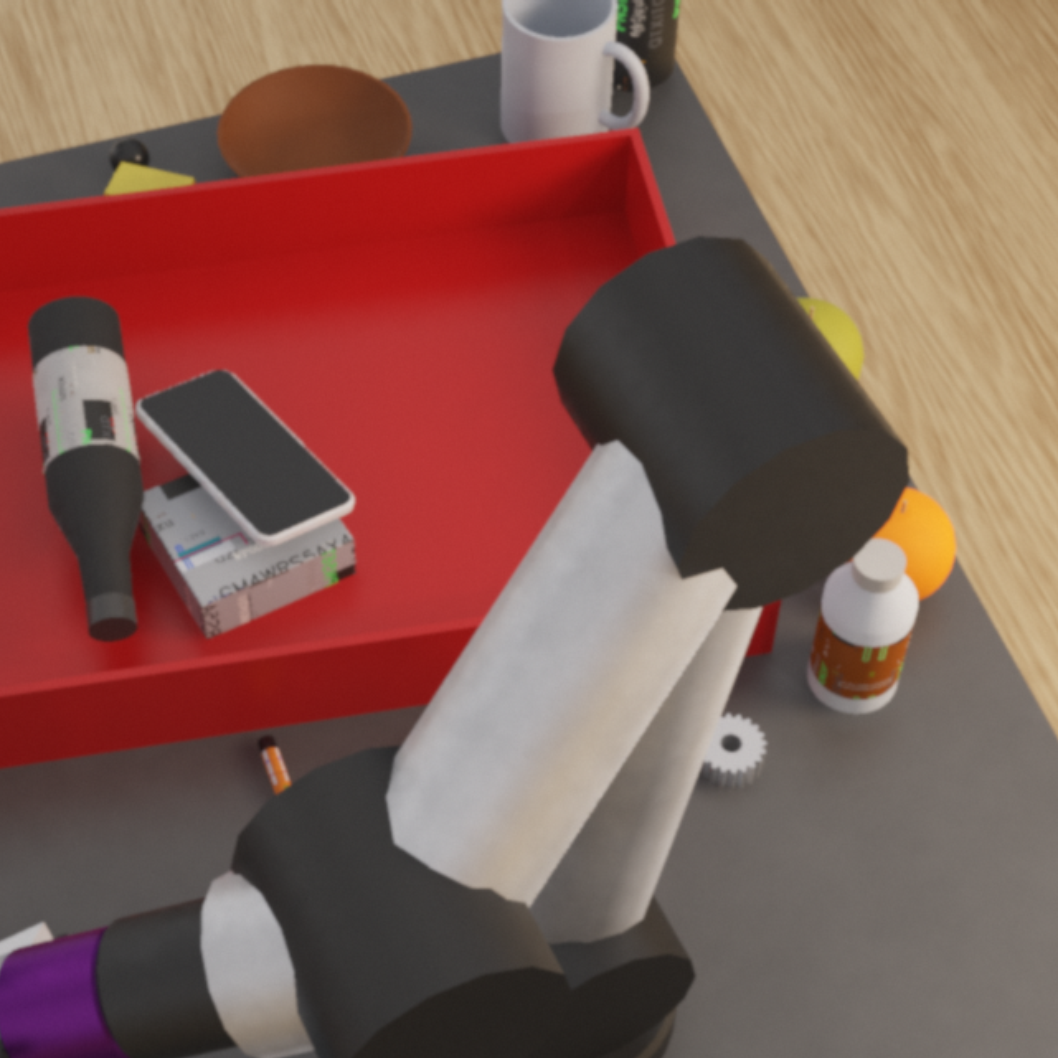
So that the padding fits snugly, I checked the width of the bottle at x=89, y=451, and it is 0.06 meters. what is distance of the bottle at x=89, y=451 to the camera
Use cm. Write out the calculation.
Actual span: about 6.0 cm (from the question)
Endpoints: (46, 475), (139, 463)
Apparent span = sqrt((139 - 46)^2 + (475 - 463)^2) = 94 px
Focal length: about 2330 px
Distance from the camera = focal length * actual span / apparent span = 2330 * 6.0 / 94 = 148.7 cm
